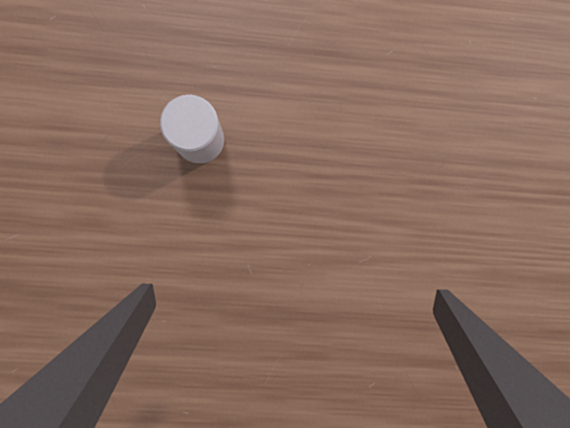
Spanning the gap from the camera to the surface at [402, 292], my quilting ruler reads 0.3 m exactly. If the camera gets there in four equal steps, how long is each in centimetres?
7.5 cm

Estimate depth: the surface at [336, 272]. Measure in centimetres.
29.7 cm

